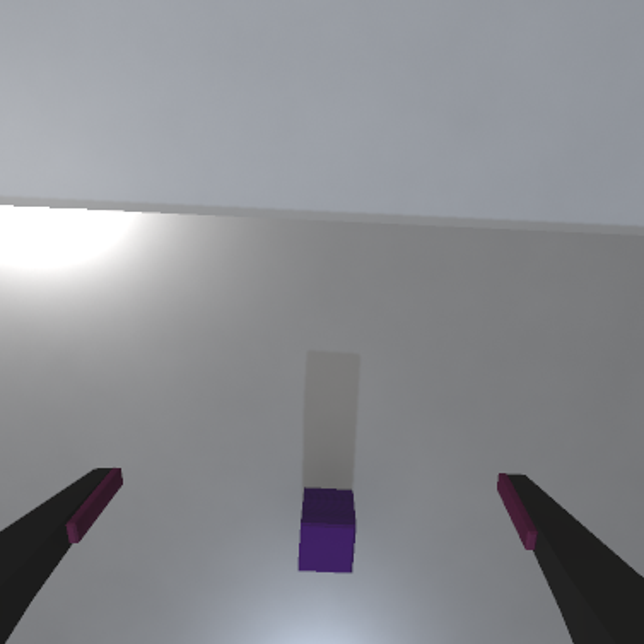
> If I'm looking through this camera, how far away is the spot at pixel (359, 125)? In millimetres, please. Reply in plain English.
Maybe 216 millimetres.
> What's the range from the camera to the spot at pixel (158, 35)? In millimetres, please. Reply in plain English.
213 millimetres, roughly.
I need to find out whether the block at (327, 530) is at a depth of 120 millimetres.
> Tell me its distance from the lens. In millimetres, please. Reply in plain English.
It's about 205 millimetres away.
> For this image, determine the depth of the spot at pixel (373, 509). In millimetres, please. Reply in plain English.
Around 239 millimetres.
